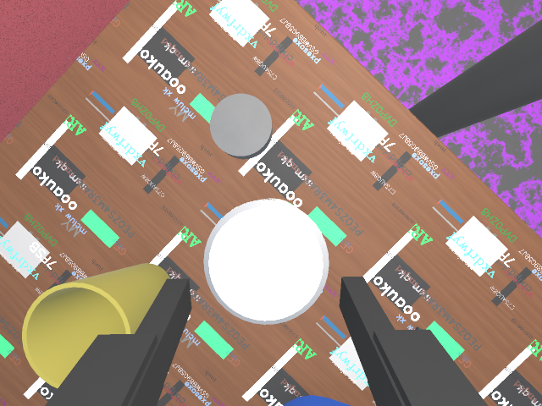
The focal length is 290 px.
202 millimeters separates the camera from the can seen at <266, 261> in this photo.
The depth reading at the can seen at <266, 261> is 202 millimeters.
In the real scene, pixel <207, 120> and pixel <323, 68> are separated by 143 millimeters, point to point.
